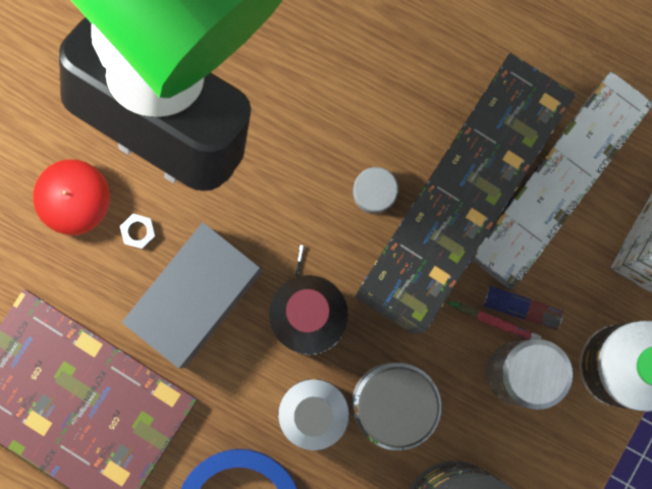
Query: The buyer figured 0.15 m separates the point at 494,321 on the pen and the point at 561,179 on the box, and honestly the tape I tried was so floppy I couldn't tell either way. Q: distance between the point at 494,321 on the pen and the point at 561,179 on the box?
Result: About 0.13 m.
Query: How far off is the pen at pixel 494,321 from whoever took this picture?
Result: About 1.36 m.
